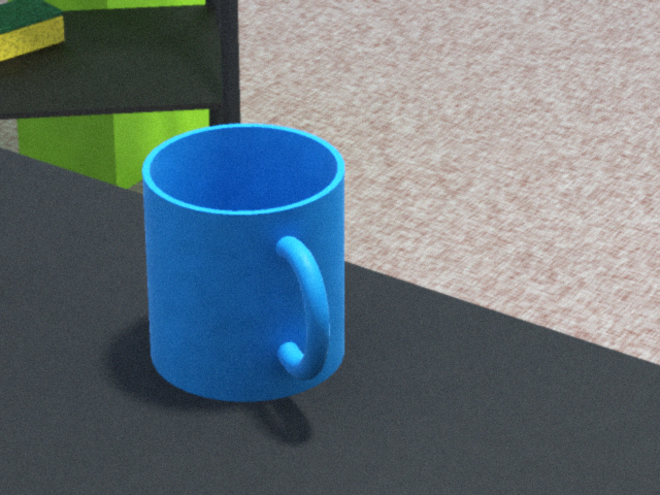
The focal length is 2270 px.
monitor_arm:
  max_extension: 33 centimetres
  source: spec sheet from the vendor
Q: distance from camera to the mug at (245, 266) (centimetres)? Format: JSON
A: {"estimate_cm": 97}
